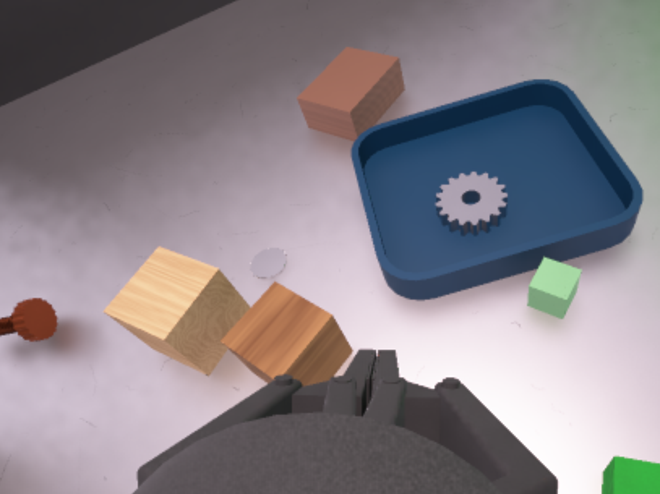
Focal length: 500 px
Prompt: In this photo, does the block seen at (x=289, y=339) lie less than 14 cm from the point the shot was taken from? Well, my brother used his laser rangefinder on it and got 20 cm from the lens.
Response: No.

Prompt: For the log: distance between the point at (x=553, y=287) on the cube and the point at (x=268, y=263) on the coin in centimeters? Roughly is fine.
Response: 15 cm.

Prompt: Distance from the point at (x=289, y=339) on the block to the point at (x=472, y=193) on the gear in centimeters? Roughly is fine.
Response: 12 cm.

